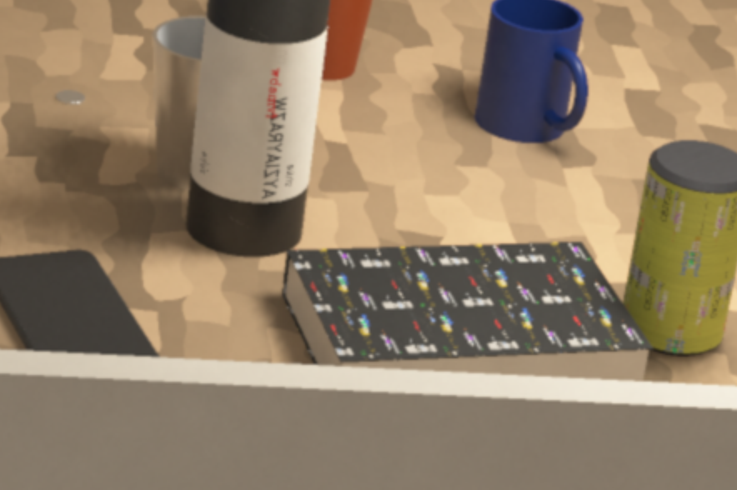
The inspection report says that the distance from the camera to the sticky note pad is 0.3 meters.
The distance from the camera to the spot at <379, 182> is 1.9 meters.
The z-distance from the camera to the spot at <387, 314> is 1.7 meters.
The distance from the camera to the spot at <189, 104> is 1.8 meters.
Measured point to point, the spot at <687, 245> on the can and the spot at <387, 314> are 0.2 meters apart.
